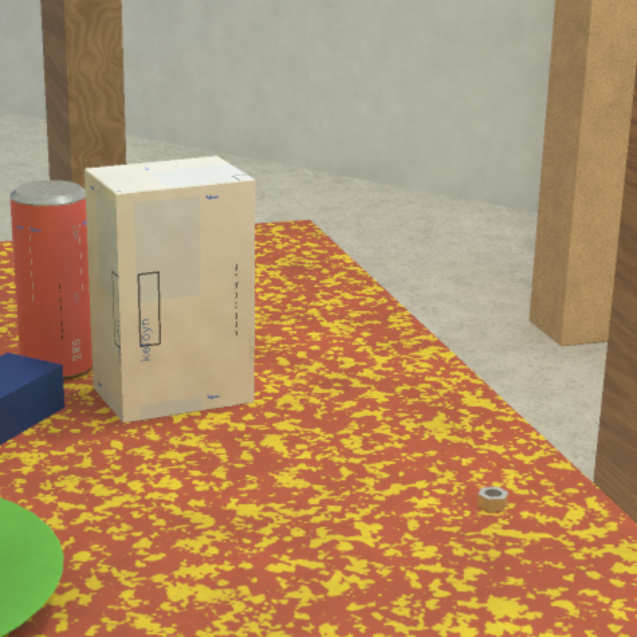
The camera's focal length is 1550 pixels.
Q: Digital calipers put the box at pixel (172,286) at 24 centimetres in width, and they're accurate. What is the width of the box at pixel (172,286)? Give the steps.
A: Physical span = 24.0 cm (from the question)
Answer: 24.0 cm
